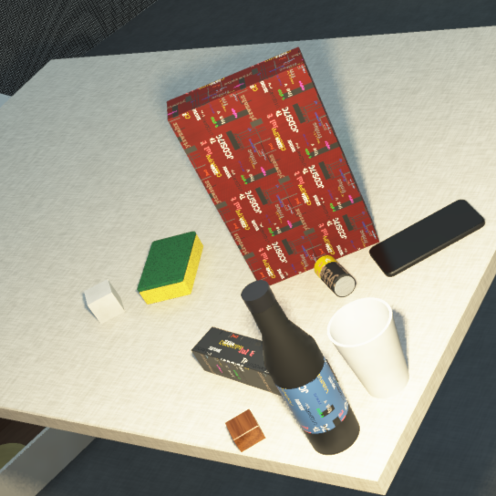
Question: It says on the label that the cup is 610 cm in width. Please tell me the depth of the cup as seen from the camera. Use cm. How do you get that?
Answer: 610 cm can't be right, so I'll go by the picture.
Real span ≈ 6.6 cm
Opposite edges: (343, 356), (399, 341)
Span in pixels = sqrt((399 - 343)^2 + (356 - 341)^2) = 58 px
Focal length ≈ 970 px
Distance from the camera = focal length * real span / span in pixels = 970 * 6.6 / 58 = 110.4 cm
